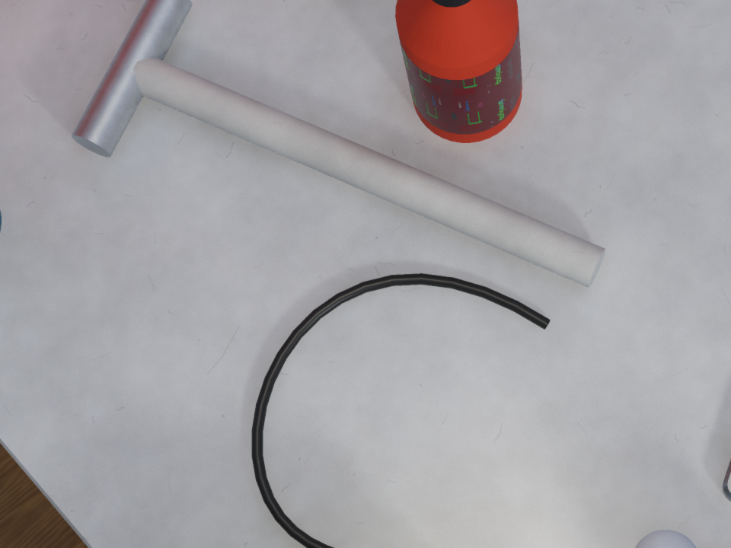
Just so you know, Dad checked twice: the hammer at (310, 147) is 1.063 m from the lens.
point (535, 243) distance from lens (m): 1.031
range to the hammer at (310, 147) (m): 1.063
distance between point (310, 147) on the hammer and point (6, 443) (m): 0.256
